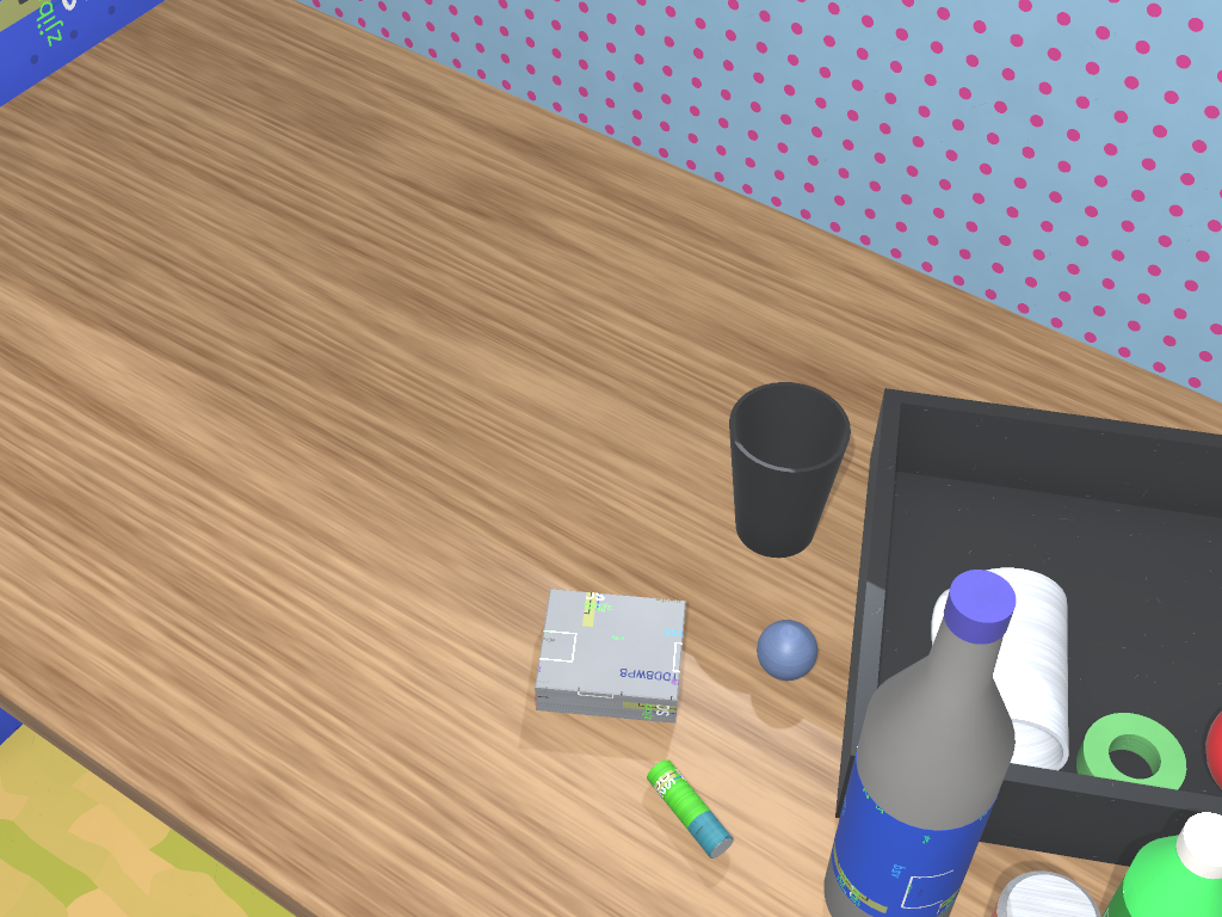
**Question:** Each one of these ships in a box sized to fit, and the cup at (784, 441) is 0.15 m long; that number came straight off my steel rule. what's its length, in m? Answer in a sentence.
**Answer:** It's 0.15 m long.

